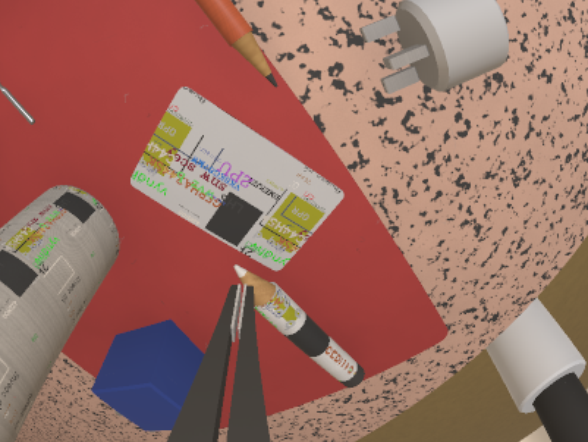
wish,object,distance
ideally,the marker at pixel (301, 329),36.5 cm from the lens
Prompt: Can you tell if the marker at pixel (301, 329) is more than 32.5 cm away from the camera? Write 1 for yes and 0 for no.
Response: 0

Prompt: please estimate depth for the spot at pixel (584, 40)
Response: 11.6 cm

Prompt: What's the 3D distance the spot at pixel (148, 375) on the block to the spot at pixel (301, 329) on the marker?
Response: 8.4 cm

